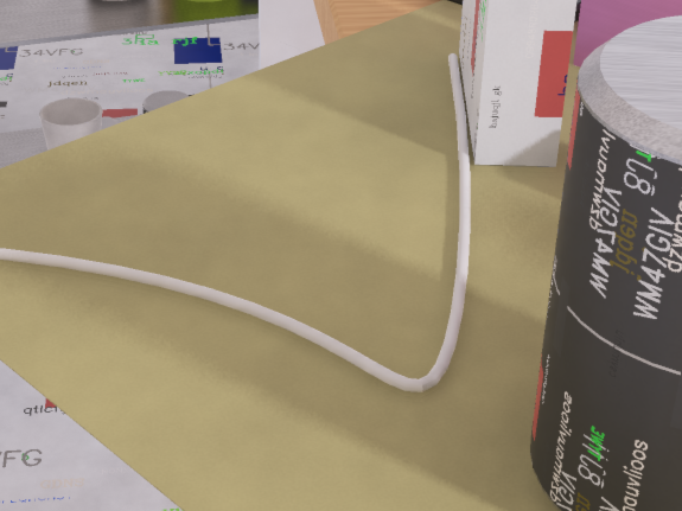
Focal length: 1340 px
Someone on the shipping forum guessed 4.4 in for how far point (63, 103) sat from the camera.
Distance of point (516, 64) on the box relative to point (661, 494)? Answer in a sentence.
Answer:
Taking depth into account, point (516, 64) on the box and point (661, 494) are 7.6 in apart.
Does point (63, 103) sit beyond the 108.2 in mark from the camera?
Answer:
Nope
